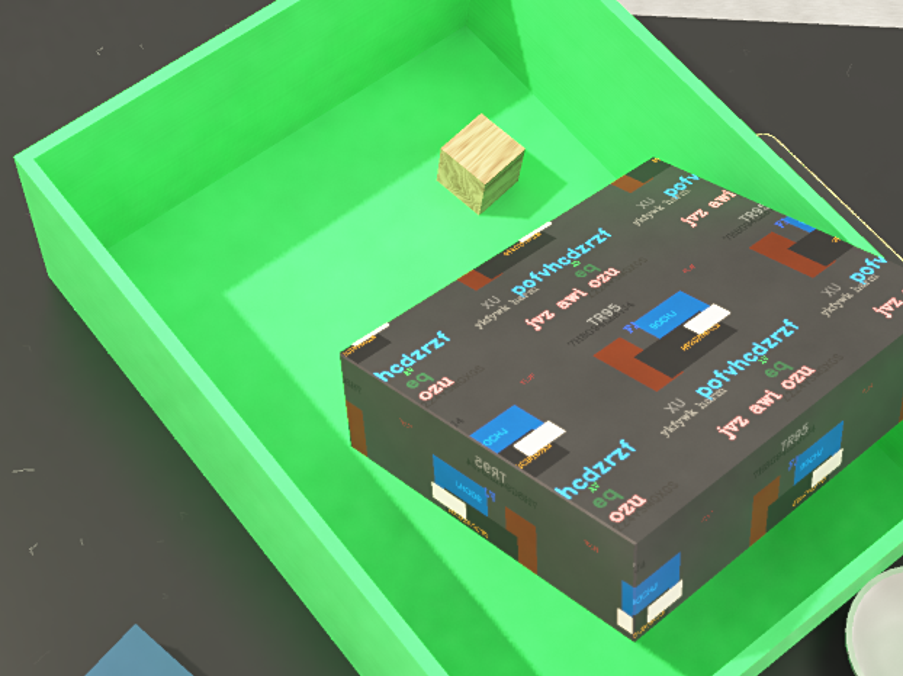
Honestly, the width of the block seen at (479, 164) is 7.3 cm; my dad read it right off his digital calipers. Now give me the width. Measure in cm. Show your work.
Real size: about 7.3 cm, as given
So the width is 7.3 cm.
